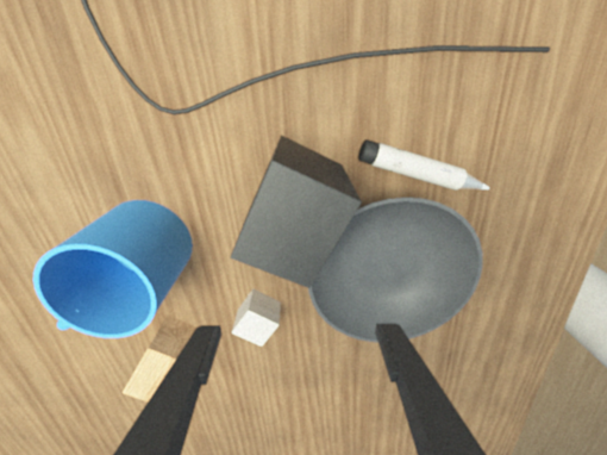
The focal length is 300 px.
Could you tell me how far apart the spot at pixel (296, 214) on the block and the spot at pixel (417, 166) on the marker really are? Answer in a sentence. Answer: The 3D distance between the spot at pixel (296, 214) on the block and the spot at pixel (417, 166) on the marker comes to 4.5 inches.
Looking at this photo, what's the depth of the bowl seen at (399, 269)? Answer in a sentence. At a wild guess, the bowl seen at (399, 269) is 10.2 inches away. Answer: The camera sees the bowl seen at (399, 269) at a depth of 11.2 inches.
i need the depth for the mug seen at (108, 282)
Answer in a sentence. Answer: The mug seen at (108, 282) has a depth from the camera of 10 inches.
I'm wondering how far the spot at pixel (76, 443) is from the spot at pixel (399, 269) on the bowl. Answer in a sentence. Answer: Measured point to point, the spot at pixel (399, 269) on the bowl and the spot at pixel (76, 443) are 19.4 inches apart.
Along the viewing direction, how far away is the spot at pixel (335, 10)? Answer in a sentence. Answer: The range from the camera to the spot at pixel (335, 10) is 7.8 inches.
